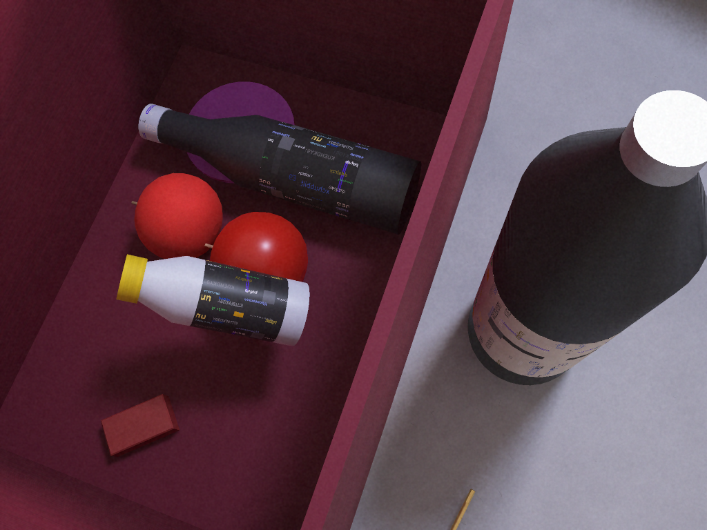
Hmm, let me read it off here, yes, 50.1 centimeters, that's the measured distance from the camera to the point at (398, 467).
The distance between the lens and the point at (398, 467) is 50.1 centimeters.
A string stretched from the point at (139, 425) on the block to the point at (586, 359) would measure 34.3 centimeters.
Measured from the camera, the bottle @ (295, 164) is 51.4 centimeters away.
